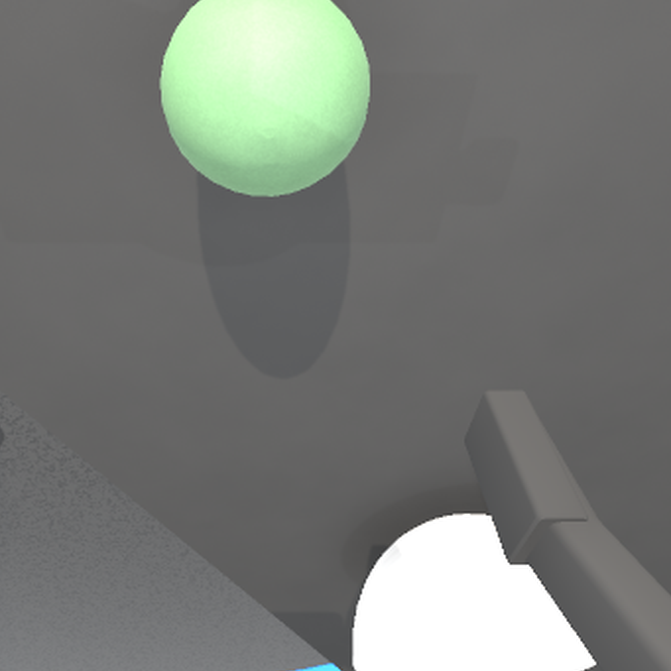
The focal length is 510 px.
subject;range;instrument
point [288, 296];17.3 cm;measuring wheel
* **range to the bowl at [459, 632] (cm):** 32.8
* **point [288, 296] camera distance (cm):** 17.3
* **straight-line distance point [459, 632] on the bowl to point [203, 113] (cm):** 32.6
